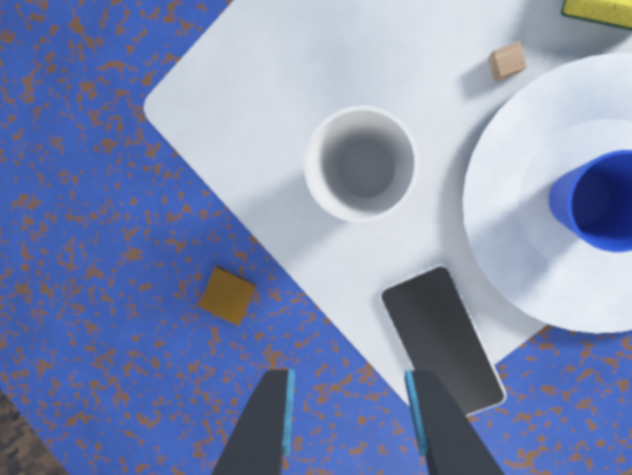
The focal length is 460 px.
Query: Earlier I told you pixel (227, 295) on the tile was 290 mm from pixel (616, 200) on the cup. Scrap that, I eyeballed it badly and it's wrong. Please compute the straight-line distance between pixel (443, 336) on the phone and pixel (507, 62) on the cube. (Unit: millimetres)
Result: About 255 mm.
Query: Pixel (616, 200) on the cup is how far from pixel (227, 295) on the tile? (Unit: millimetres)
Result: Roughly 376 mm in a straight line.
